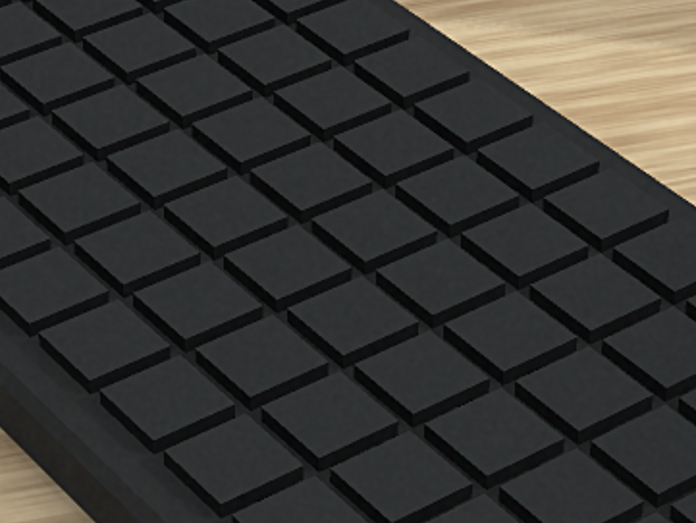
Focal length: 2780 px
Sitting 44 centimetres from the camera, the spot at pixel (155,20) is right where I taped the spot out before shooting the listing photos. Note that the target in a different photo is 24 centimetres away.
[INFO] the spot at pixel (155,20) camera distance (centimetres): 44
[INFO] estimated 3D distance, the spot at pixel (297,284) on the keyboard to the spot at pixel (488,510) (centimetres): 5
